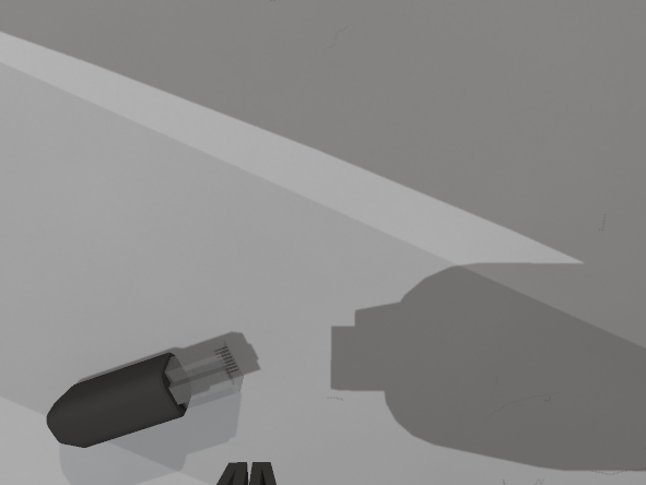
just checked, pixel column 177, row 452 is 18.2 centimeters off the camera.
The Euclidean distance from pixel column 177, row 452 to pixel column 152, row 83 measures 9.8 centimeters.
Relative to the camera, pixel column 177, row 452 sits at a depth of 18.2 centimeters.
